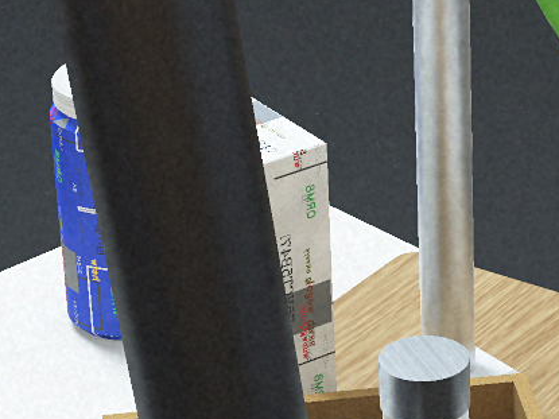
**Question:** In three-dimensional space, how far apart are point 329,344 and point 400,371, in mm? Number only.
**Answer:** 473

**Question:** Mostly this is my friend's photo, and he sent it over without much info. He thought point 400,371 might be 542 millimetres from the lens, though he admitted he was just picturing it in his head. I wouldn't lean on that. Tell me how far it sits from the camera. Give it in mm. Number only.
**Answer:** 980

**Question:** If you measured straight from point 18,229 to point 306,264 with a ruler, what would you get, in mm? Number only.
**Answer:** 2026

